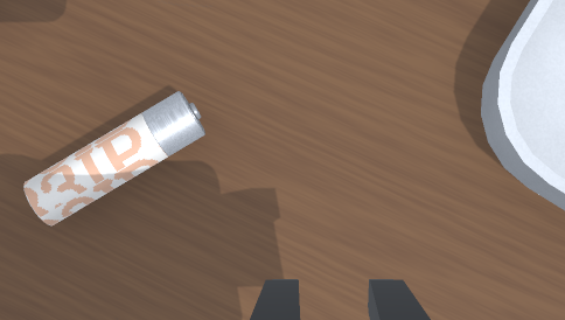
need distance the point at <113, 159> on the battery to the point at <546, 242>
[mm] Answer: 121 mm
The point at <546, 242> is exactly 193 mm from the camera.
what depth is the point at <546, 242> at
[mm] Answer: 193 mm
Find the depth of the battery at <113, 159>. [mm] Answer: 184 mm
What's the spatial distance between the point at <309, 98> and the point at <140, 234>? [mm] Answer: 62 mm
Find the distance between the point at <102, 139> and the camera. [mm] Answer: 186 mm
